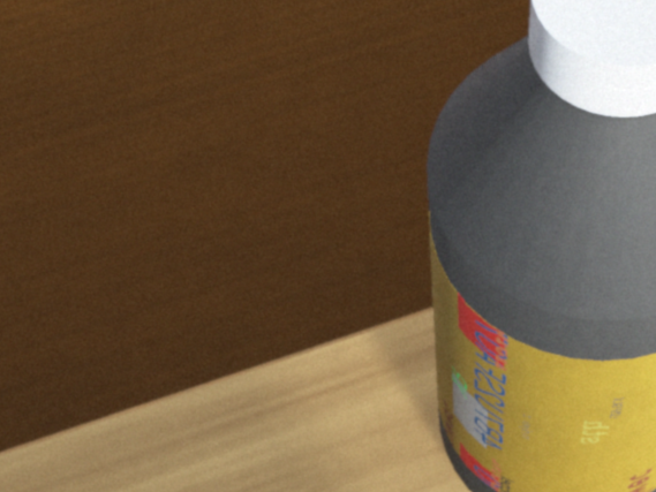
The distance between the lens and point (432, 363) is 14.5 inches.
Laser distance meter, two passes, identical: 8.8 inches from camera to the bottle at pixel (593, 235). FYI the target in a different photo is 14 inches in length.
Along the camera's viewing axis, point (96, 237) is 31.3 inches out.
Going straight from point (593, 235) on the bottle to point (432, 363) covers 5.1 inches.
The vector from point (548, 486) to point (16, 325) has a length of 23.3 inches.
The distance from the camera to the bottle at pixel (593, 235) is 8.8 inches.
